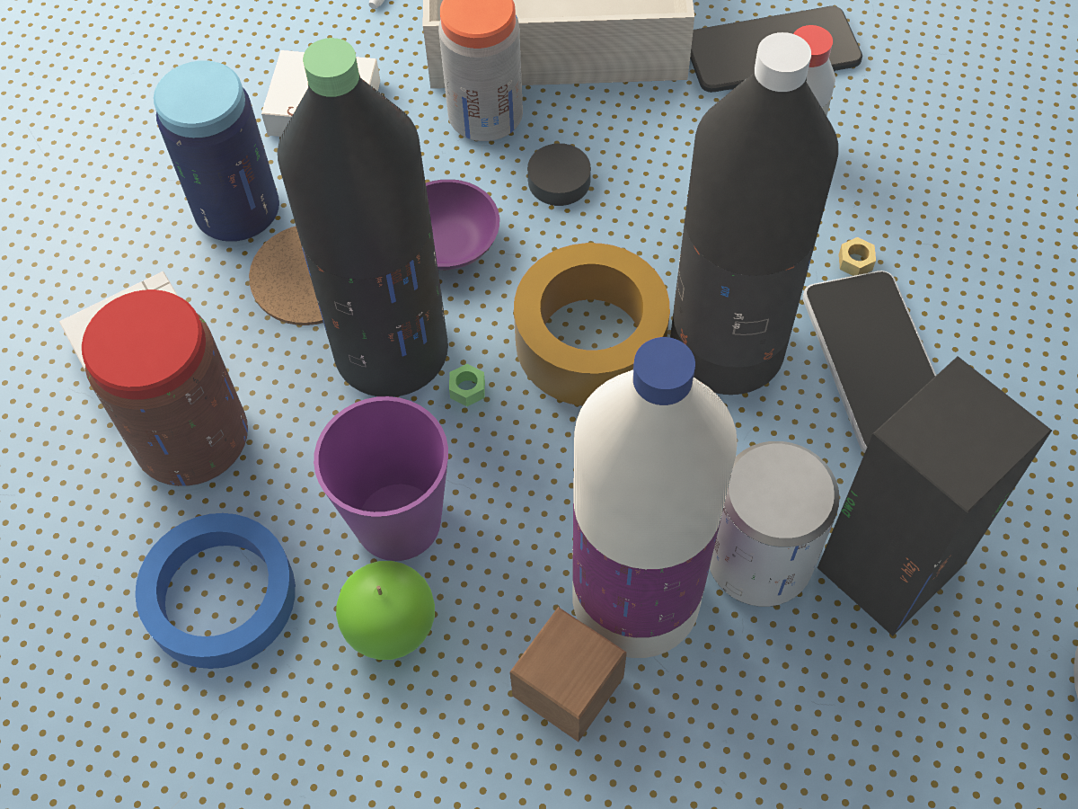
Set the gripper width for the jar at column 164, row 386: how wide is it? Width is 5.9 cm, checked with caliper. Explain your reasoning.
Real size = 5.9 cm (as stated)
Answer: 5.9 cm
